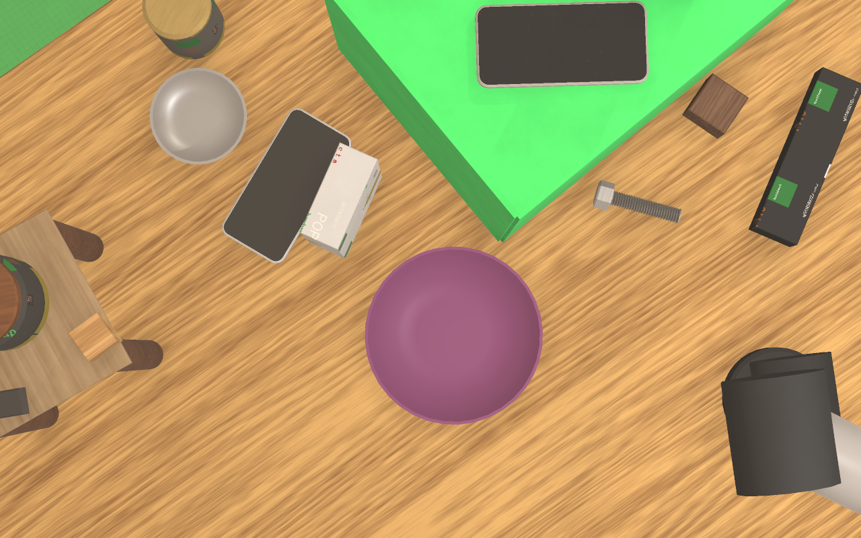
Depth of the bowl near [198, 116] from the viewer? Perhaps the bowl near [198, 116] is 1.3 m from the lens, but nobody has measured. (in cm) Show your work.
Real size ≈ 9.7 cm
Edge pixels: (150, 116), (246, 116)
Apparent size = 246 - 150 = 96 px
Focal length ≈ 1720 px
Depth = focal length * real size / apparent size = 1720 * 9.7 / 96 = 173.8 cm
